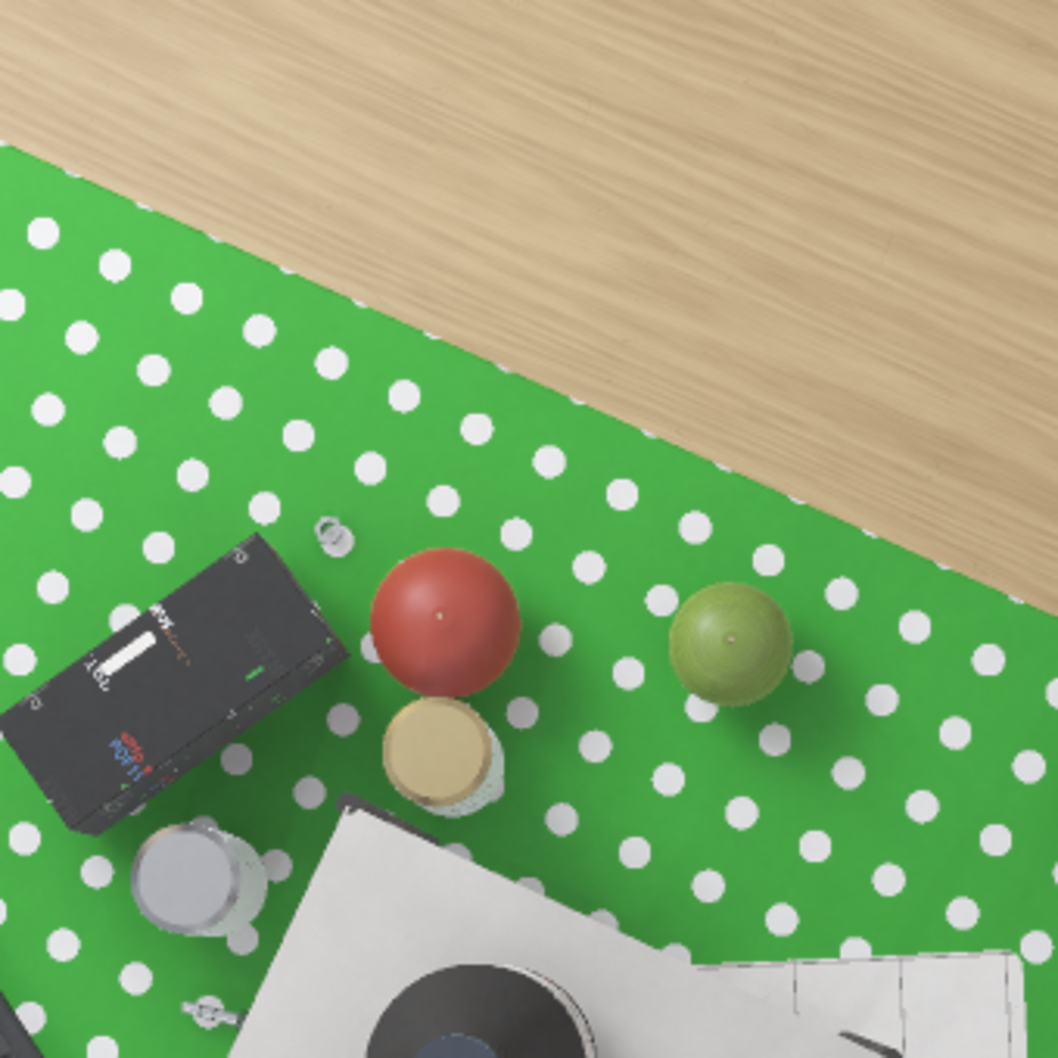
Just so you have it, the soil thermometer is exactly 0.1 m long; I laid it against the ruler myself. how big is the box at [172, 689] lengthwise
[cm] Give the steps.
Depth ≈ 208.8 cm
Endpoints: (39, 782), (302, 594)
Span in the image = √((302 − 39)² + (782 − 594)²) = 323 px
Focal length ≈ 4270 px
True span = depth × span in the image ÷ focal length = 208.8 × 323 ÷ 4270 = 15.8 cm
